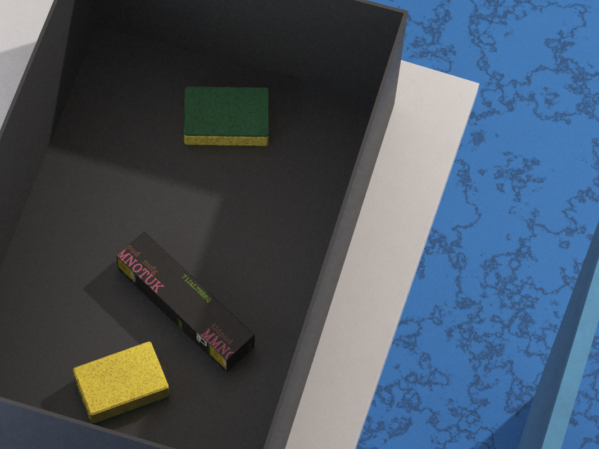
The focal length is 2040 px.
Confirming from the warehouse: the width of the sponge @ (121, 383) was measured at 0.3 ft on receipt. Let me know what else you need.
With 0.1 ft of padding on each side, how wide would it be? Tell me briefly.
It works out to 0.5 ft.
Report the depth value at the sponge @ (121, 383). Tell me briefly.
10.2 ft.
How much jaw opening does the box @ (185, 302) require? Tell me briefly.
0.2 ft
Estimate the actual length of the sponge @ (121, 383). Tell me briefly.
0.4 ft.
